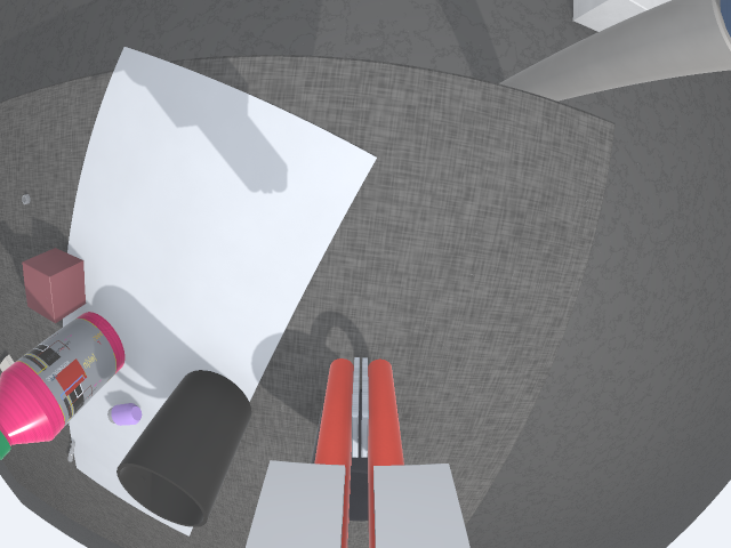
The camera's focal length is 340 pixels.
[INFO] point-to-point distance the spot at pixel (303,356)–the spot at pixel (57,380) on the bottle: 0.206 metres
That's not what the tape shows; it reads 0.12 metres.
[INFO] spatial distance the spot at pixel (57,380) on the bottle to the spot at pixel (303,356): 0.12 metres
